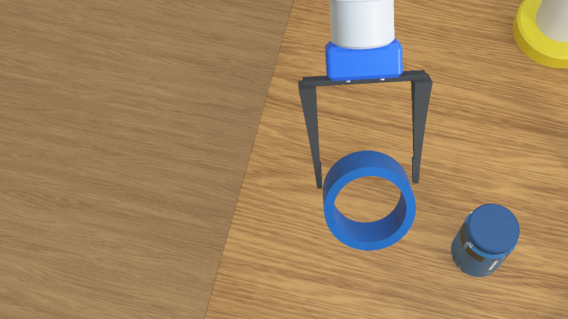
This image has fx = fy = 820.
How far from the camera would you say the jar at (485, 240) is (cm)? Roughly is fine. 103 cm
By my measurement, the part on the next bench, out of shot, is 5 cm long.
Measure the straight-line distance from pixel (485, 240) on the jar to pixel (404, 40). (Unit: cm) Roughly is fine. 38 cm
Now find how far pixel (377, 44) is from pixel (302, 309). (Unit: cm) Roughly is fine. 46 cm
